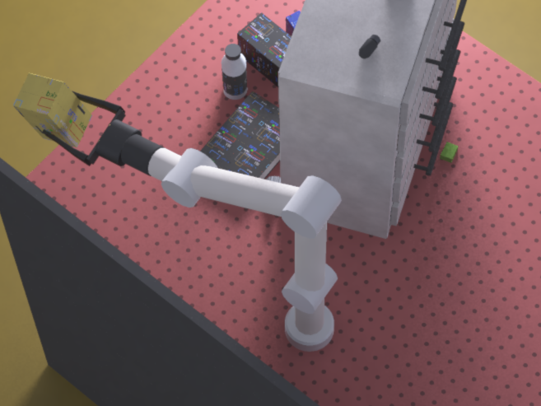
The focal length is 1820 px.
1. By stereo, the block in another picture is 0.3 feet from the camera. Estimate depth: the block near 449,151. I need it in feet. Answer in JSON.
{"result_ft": 11.3}
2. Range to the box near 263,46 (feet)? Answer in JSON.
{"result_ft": 11.5}
